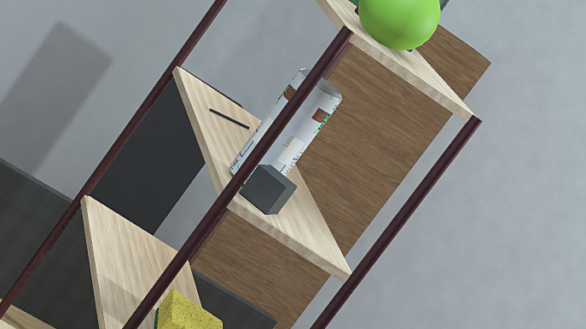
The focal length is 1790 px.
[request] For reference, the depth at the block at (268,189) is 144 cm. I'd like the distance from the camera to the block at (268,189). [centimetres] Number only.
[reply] 144
